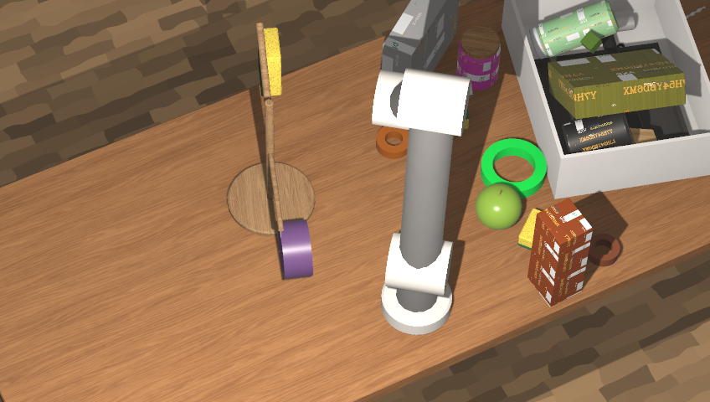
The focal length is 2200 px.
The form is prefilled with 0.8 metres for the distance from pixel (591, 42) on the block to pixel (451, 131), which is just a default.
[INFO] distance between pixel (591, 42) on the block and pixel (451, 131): 0.7 metres
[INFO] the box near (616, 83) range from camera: 3.8 metres
